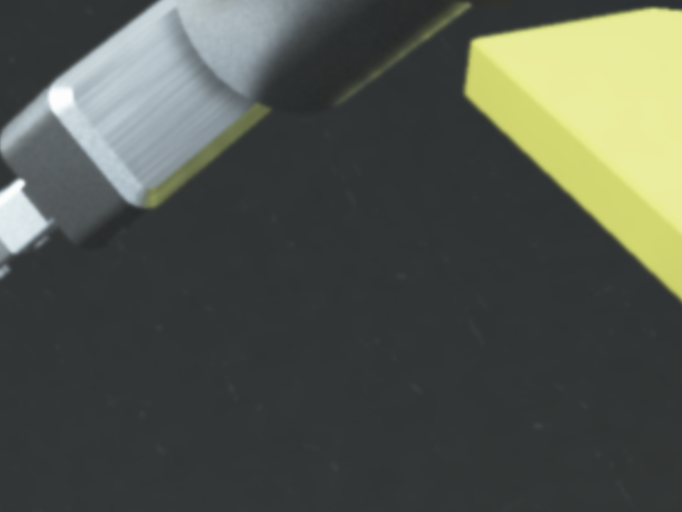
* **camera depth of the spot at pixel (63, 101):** 57 cm
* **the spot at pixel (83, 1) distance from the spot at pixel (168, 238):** 41 cm
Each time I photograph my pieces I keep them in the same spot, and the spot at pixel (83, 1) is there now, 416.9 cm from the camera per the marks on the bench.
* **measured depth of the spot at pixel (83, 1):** 416.9 cm
